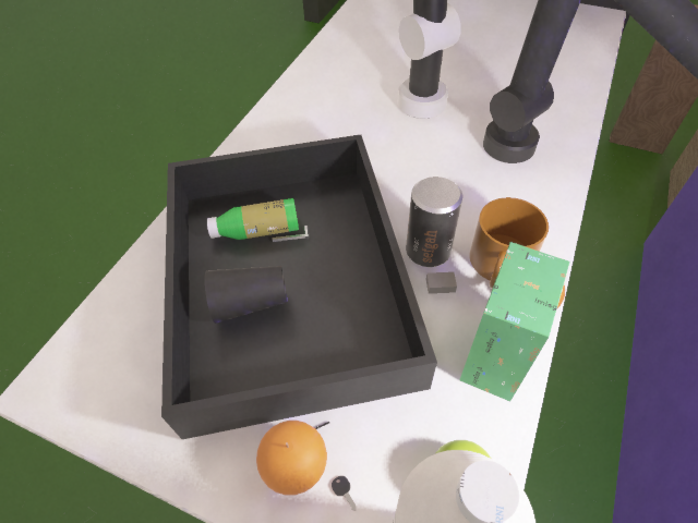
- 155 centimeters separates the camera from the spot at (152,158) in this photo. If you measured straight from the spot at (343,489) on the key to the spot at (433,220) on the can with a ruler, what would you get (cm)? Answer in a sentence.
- From the spot at (343,489) on the key to the spot at (433,220) on the can it is 26.7 cm.
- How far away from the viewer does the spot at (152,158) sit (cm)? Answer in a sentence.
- Measured from the camera, the spot at (152,158) is 155 cm away.
